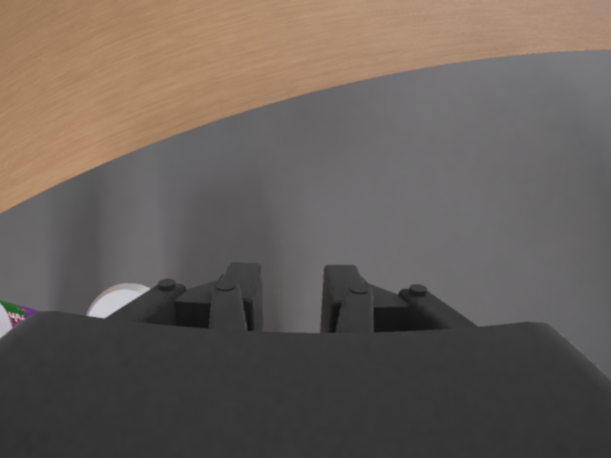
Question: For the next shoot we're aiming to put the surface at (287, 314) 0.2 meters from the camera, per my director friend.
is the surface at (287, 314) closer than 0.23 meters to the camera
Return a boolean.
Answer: False

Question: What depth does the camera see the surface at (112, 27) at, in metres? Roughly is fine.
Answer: 1.28 meters

